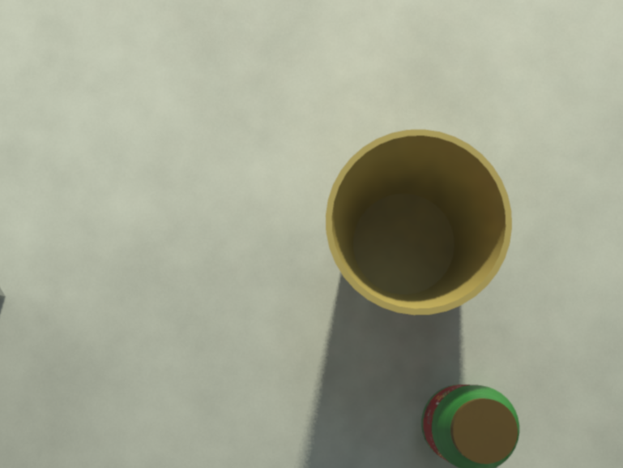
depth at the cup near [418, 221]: 772mm
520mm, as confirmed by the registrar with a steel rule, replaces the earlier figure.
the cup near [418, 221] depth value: 520mm
